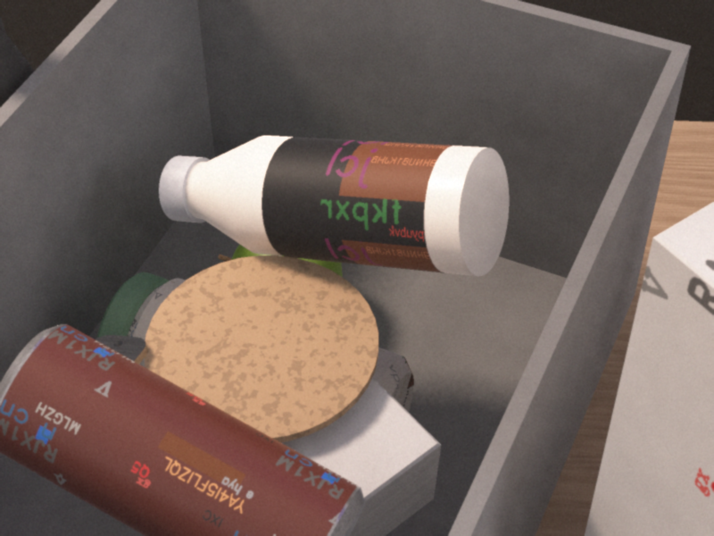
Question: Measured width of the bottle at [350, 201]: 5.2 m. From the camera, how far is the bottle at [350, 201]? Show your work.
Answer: 5.2 m can't be right, so I'll go by the picture.
True span ≈ 5.2 cm
Opposite edges: (330, 261), (337, 139)
Span in the image = √((337 - 330)² + (261 - 139)²) = 122 px
Focal length ≈ 1360 px
Depth = focal length · true span / span in the image = 1360 · 5.2 / 122 = 58.0 cm
